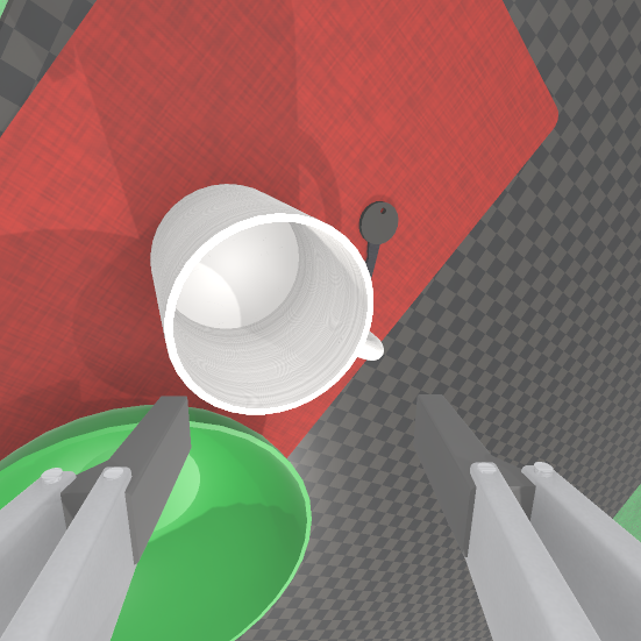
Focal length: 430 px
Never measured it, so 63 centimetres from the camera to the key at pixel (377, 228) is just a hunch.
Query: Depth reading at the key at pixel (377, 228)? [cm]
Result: 28 centimetres
